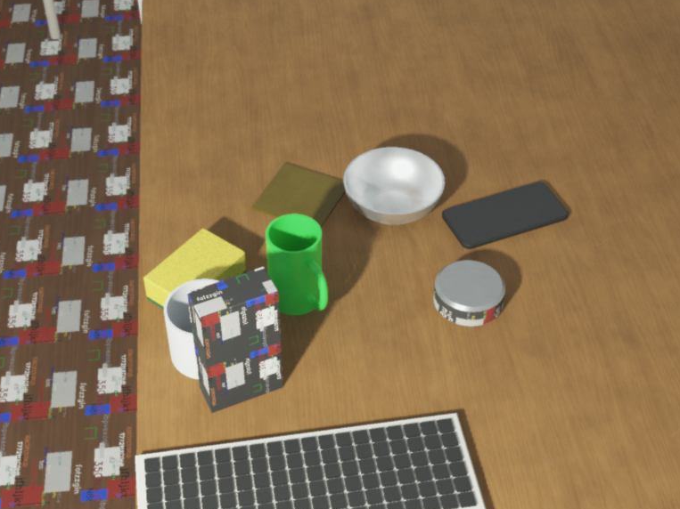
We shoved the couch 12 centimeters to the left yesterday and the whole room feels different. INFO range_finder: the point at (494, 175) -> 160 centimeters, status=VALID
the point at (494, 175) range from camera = 160 centimeters
